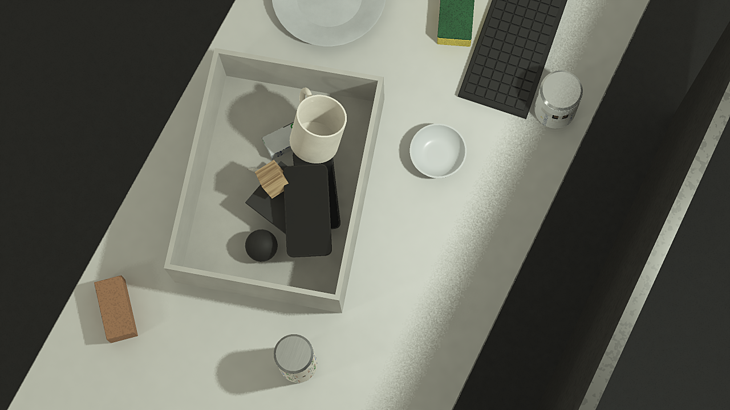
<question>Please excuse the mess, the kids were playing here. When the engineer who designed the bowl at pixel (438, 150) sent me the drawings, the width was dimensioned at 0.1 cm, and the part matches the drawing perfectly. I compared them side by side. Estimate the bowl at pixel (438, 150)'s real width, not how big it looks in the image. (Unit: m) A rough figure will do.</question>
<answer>It looks closer to 0.1 metres, so I'd double-check that 0.1 cm.</answer>
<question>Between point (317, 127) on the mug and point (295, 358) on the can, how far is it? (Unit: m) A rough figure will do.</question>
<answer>0.4 metres</answer>
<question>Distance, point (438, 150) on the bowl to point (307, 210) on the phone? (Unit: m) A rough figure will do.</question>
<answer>0.3 metres</answer>
